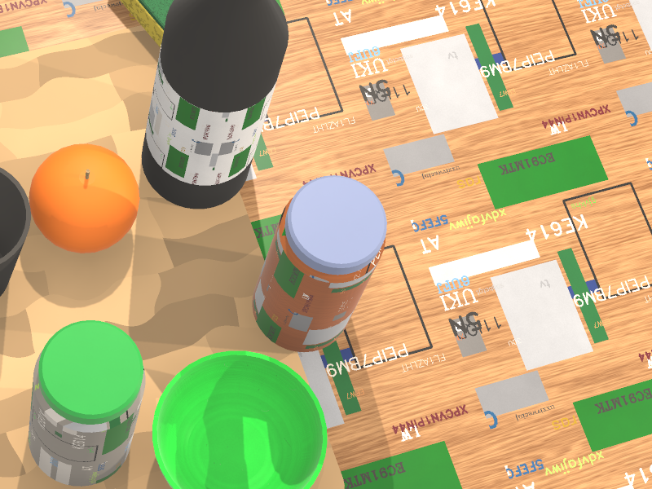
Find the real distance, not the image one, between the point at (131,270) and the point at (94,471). 15.8cm
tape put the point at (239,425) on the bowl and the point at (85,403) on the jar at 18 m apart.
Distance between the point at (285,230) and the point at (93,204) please 14.5cm
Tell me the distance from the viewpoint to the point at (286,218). 118.6cm
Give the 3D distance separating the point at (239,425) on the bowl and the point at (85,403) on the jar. About 17.9cm, going by the photo. Is 18 m a typo?
